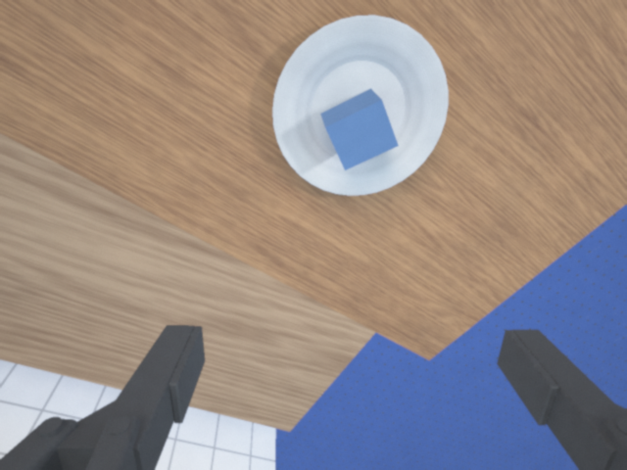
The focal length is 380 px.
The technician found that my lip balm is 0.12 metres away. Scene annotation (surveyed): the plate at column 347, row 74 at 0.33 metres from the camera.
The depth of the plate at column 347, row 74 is 0.33 metres.
